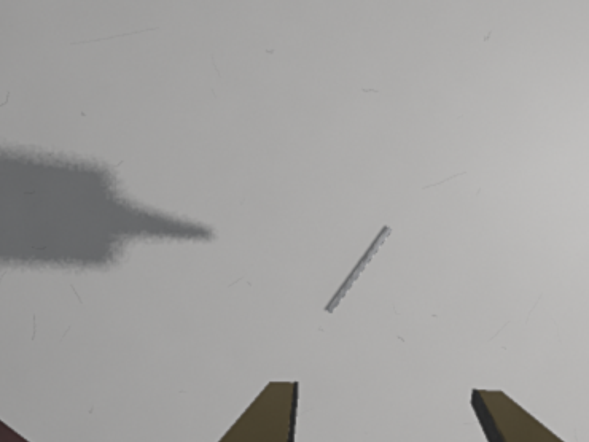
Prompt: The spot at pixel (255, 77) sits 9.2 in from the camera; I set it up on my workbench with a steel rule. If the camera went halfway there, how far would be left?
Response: 4.6 in

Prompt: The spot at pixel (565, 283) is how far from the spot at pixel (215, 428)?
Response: 7.7 in

